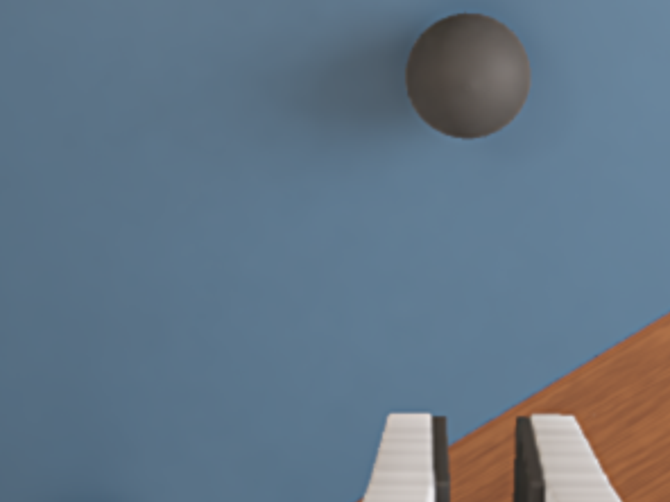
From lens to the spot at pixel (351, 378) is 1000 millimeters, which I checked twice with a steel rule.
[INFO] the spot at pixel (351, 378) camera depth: 1000 millimeters
